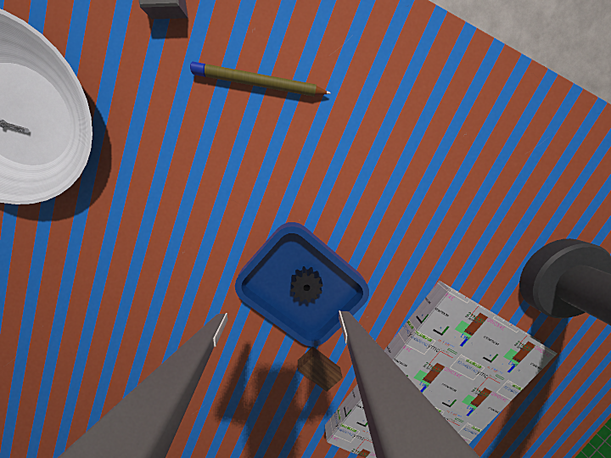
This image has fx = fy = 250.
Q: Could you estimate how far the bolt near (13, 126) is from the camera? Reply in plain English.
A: Its depth is about 21.8 centimeters.
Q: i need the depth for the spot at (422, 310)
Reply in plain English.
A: Roughly 28.5 centimeters from the viewpoint.
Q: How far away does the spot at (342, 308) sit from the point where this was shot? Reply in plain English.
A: Estimated at 28.4 centimeters.
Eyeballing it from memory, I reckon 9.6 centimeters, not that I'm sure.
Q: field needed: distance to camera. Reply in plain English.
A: Estimated at 28.4 centimeters.
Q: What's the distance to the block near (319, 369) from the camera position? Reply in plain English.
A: About 29 centimeters from the camera.
